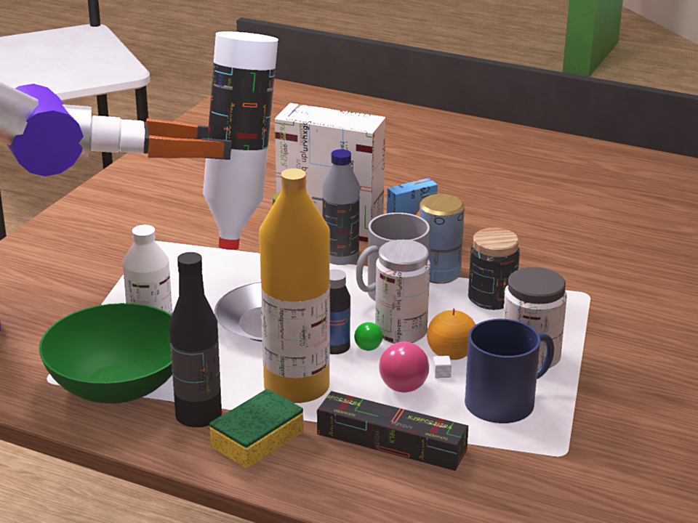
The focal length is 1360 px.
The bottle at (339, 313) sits 1.84 metres from the camera.
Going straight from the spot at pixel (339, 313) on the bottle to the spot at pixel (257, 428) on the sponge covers 0.24 metres.
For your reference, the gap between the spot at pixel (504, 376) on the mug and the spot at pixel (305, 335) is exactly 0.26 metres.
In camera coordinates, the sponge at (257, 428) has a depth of 1.68 metres.
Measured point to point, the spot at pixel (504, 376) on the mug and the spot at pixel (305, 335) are 0.26 metres apart.
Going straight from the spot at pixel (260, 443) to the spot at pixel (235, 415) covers 0.06 metres.
